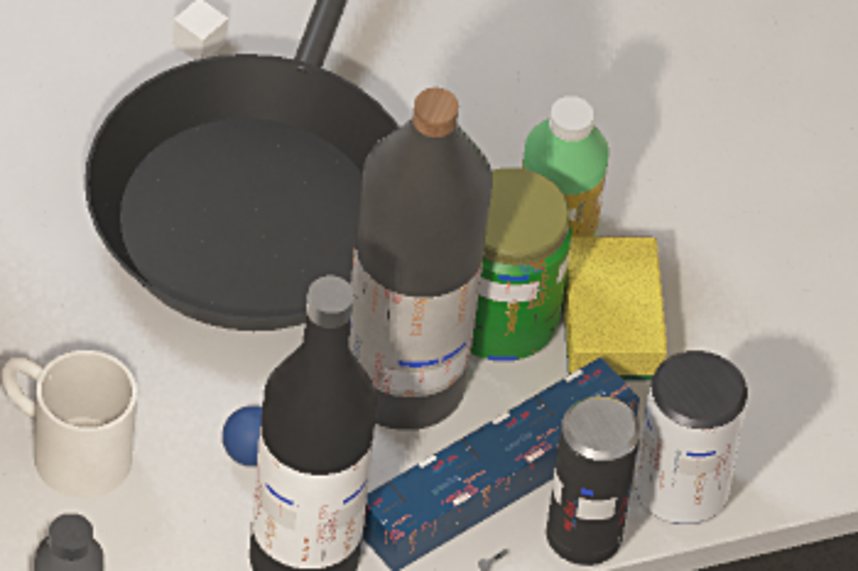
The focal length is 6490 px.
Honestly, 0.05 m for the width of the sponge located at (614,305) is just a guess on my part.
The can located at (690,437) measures 0.06 m across.
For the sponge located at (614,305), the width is 0.07 m.
